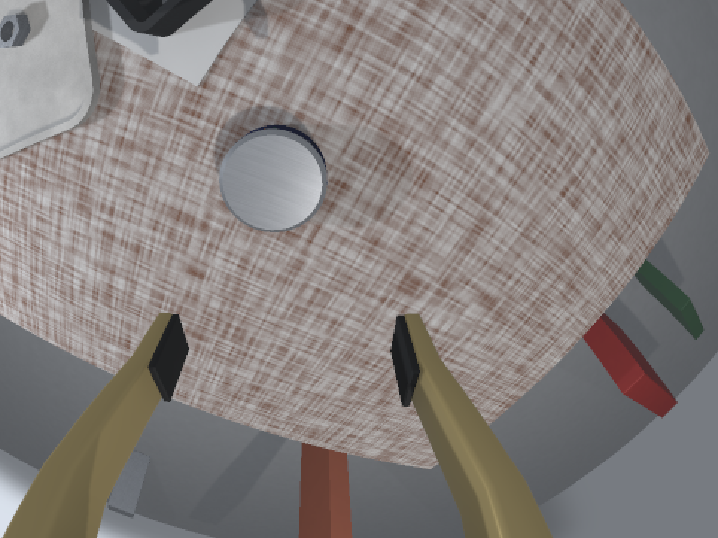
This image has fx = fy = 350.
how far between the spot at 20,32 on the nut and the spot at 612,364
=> 1760 mm
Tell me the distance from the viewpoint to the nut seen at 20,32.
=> 156 mm
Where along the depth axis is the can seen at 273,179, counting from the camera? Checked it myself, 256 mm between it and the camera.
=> 256 mm
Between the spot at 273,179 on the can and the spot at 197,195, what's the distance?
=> 86 mm
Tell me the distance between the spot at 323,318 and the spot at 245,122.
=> 211 mm
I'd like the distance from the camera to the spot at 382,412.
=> 464 mm
